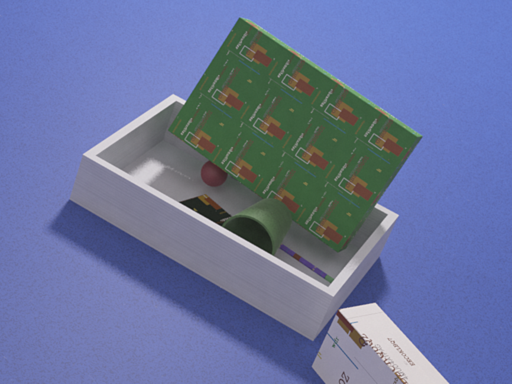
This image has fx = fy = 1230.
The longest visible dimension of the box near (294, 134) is 0.3 m.
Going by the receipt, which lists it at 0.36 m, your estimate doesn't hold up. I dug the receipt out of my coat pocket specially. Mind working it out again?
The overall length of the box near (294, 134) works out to 0.36 m.
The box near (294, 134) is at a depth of 2.02 m.
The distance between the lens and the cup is 1.92 m.
